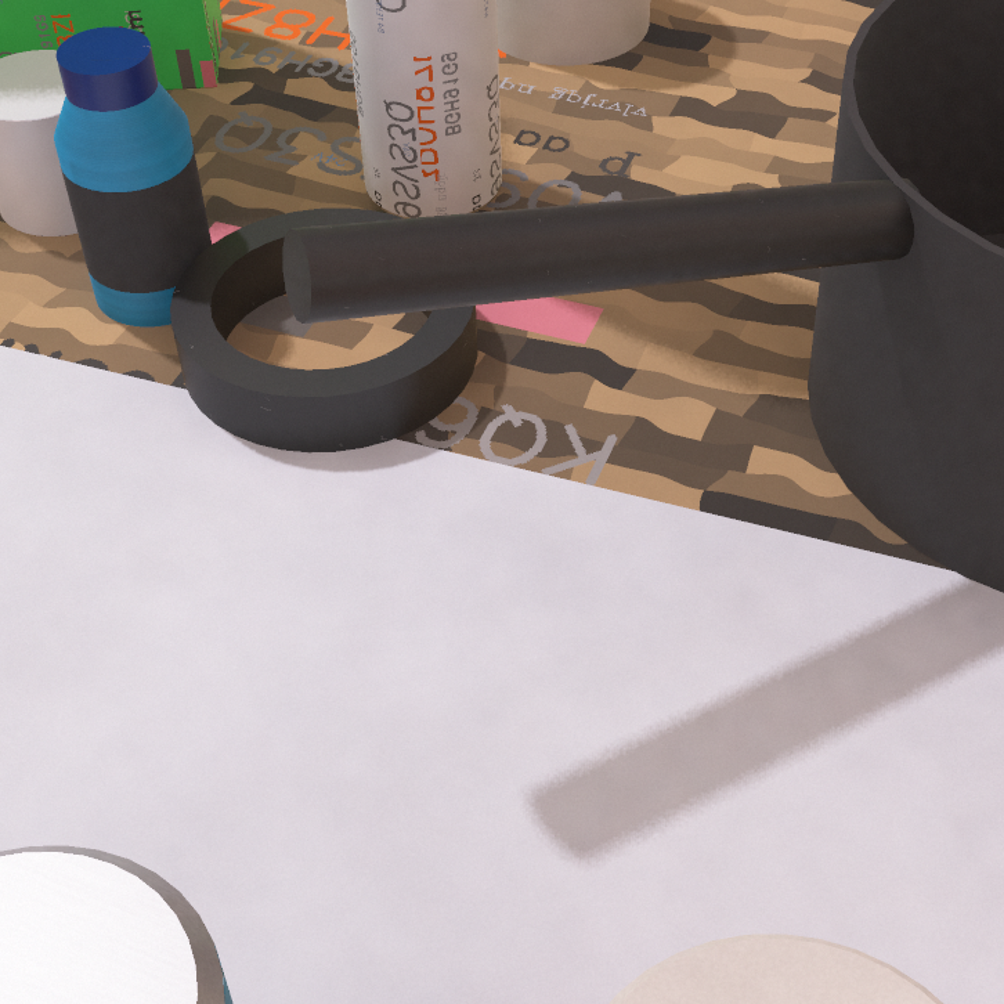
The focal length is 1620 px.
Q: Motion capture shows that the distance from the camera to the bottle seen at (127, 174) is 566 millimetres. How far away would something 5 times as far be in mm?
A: 2830
